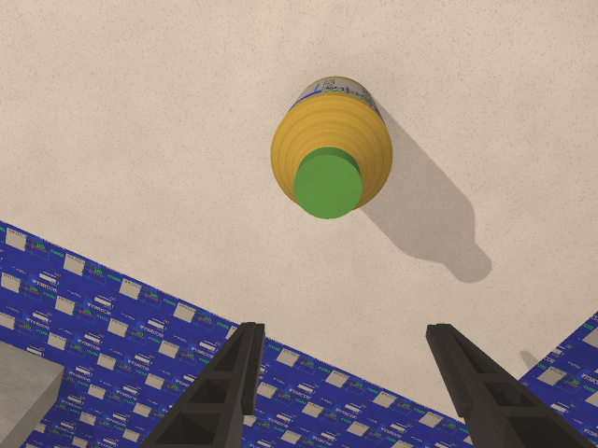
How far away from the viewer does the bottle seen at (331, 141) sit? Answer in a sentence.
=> It's roughly 17.5 centimetres from the lens.
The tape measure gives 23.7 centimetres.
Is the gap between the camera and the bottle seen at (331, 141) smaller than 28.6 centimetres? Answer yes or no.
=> yes
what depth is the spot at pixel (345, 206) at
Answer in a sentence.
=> The depth is 22.7 centimetres.
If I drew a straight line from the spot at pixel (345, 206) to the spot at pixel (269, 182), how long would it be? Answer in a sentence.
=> I get 21.9 centimetres.
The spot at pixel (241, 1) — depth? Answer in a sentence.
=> The depth is 35.6 centimetres.
